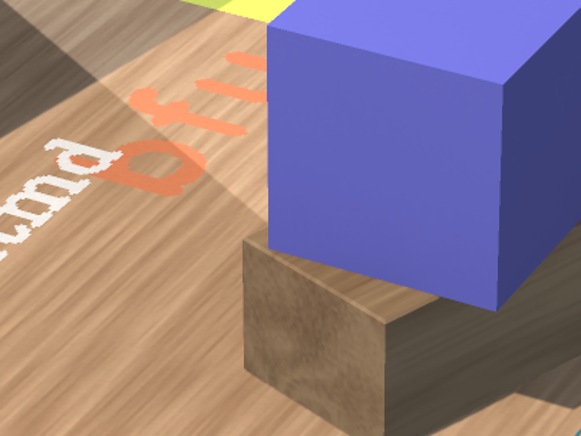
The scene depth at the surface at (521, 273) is 464 mm.
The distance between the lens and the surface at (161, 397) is 480 mm.
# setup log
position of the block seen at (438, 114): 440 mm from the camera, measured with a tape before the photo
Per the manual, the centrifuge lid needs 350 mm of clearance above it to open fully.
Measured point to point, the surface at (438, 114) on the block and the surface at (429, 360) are 34 mm apart.
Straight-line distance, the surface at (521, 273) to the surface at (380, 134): 25 mm.
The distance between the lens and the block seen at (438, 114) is 440 mm.
